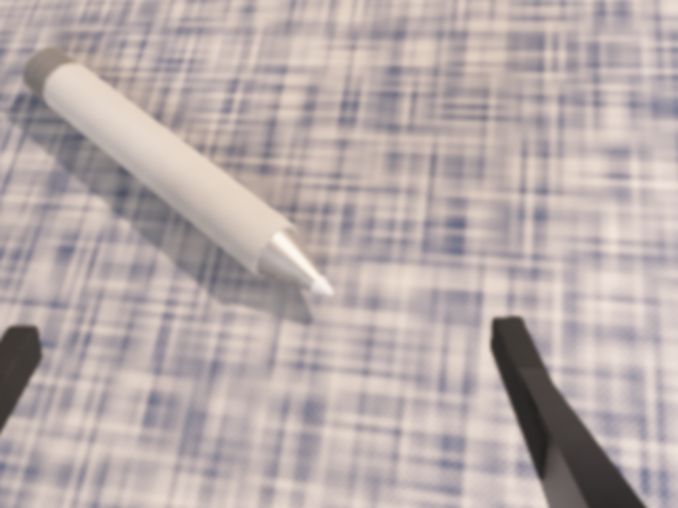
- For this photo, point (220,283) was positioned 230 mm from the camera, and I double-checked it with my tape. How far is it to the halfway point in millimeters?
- 115 mm
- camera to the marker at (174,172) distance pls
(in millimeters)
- 227 mm
